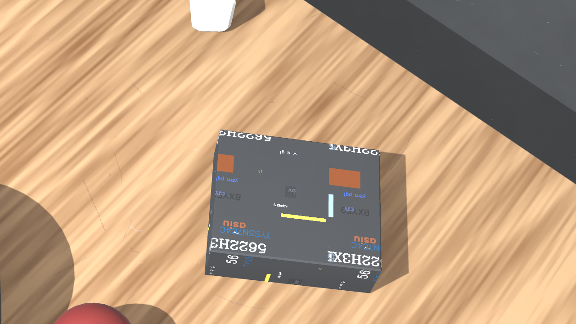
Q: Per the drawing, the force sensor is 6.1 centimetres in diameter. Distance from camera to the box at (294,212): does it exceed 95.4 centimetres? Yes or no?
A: no
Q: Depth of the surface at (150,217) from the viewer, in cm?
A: around 63.1 centimetres
